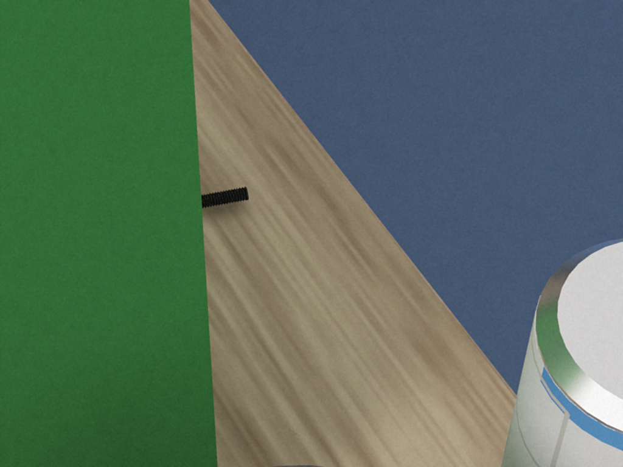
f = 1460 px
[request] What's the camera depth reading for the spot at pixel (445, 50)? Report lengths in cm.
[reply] 158.8 cm.
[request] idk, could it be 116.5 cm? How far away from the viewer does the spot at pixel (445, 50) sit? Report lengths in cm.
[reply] 158.8 cm.
